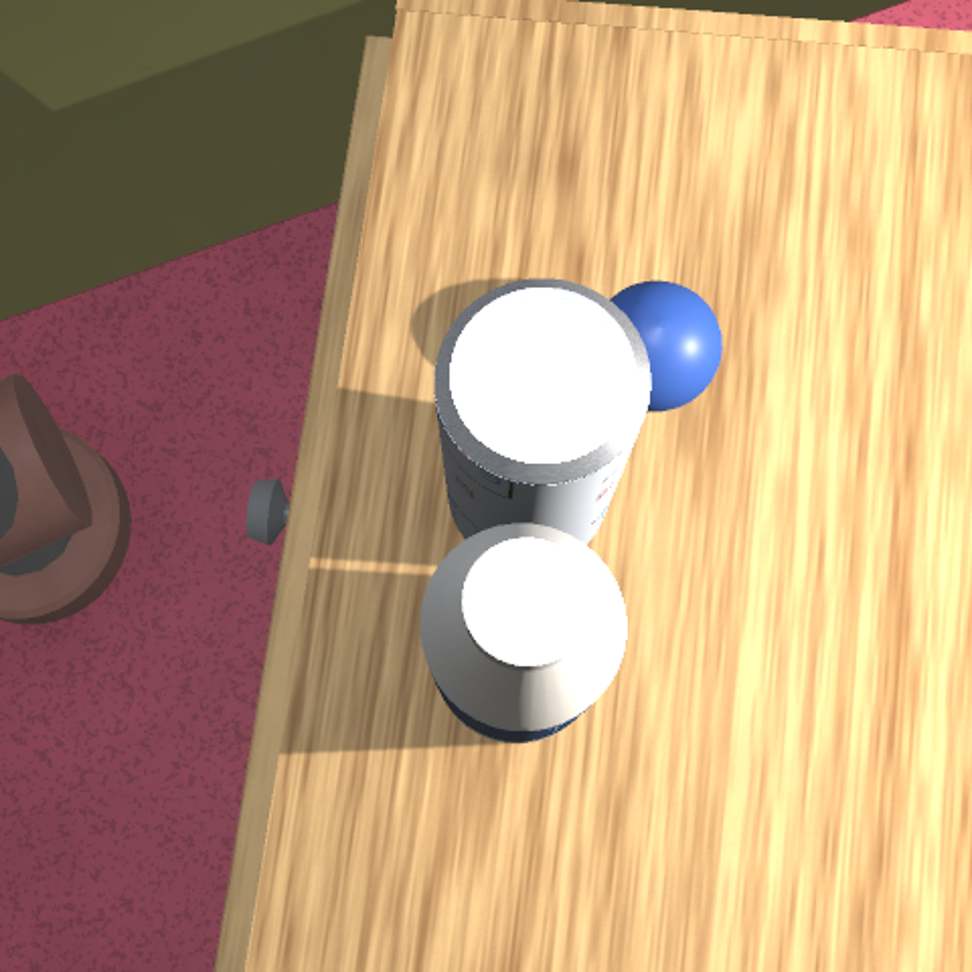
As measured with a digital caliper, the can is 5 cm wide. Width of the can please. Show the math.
Real size ≈ 5.0 cm (from the question)
There's nothing to calculate: the width is 5.0 cm.
